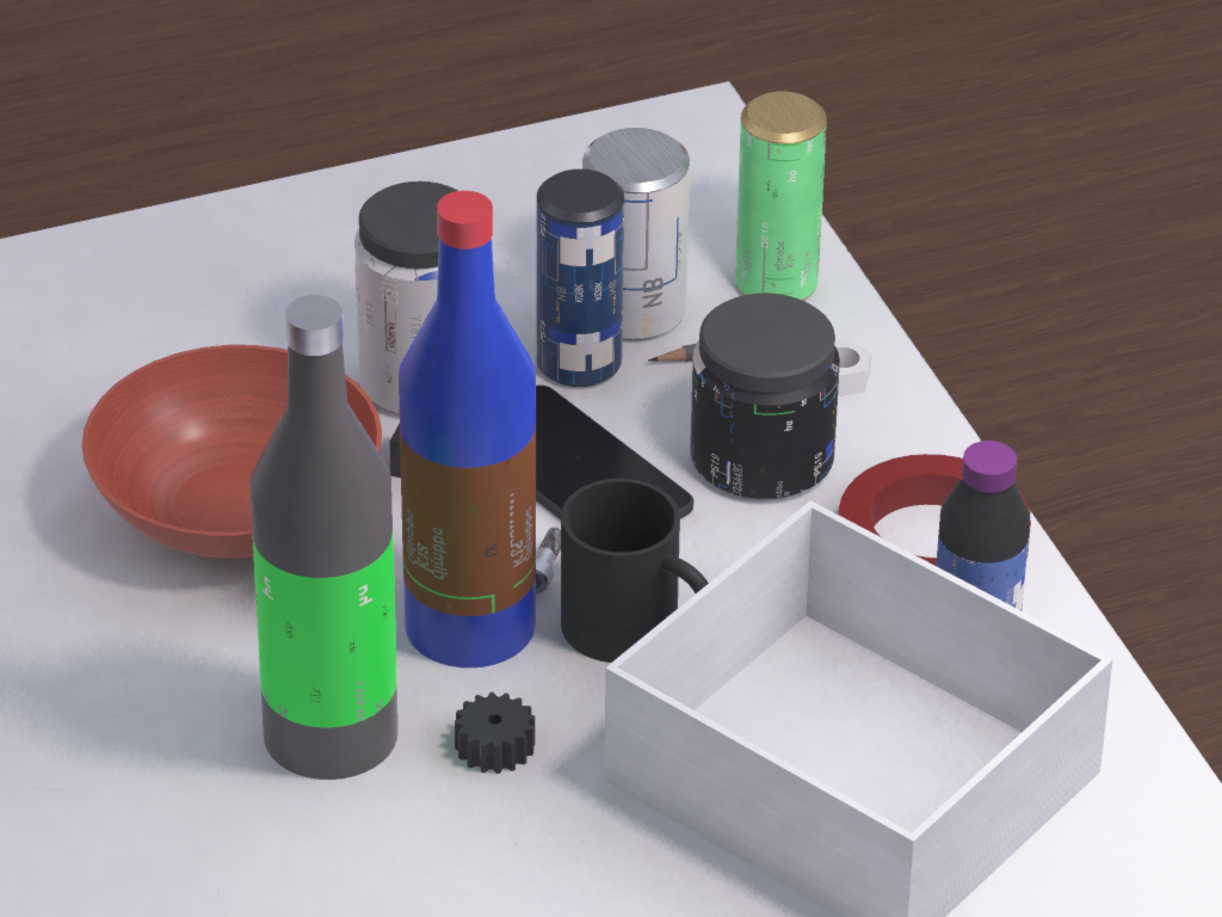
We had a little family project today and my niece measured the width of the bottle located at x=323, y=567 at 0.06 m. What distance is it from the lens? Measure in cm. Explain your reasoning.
Real size ≈ 6.0 cm, as given
Endpoints: (253, 540), (391, 534)
Size in pixels = √((391 − 253)² + (540 − 534)²) = 138 px
Focal length ≈ 4510 px
Depth = focal length × real size ÷ size in pixels = 4510 × 6.0 ÷ 138 = 196.1 cm
